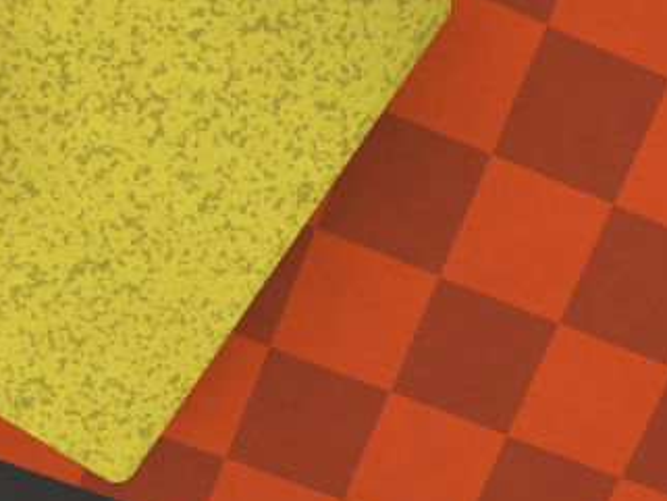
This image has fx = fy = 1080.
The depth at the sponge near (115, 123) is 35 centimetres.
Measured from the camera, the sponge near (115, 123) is 35 centimetres away.
